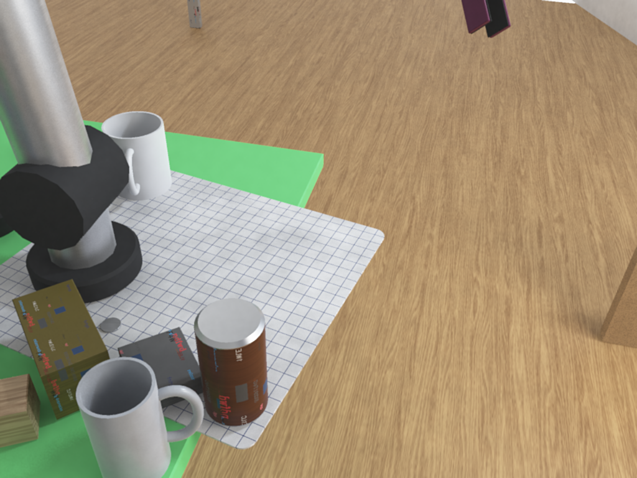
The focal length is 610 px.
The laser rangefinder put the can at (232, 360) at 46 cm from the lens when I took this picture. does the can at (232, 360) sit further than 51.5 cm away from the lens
no

